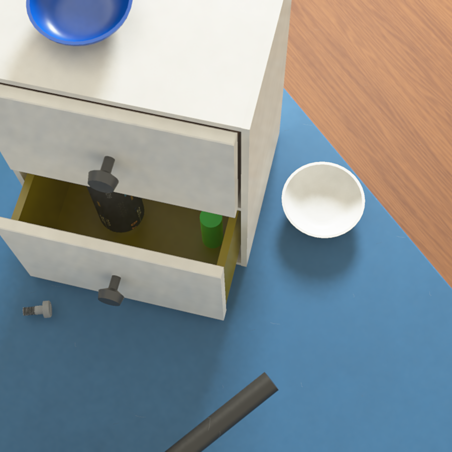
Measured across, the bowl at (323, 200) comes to 9.4 cm.
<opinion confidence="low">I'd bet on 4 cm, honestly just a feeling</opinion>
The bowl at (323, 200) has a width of 9.4 cm.
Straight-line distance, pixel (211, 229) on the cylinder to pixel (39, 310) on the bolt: 21.6 cm.
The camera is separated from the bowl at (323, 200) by 98.8 cm.
